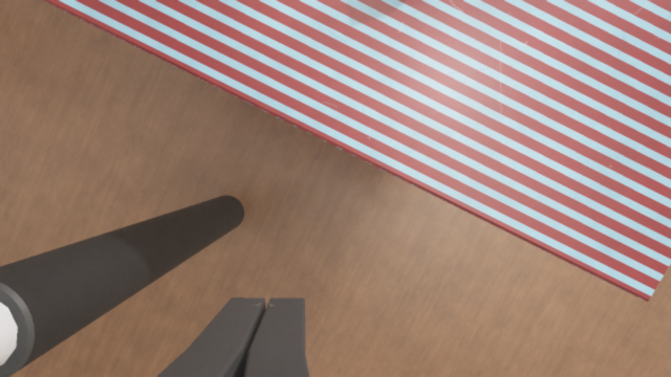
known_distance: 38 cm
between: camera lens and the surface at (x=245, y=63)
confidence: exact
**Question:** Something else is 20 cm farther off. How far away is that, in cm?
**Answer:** 58

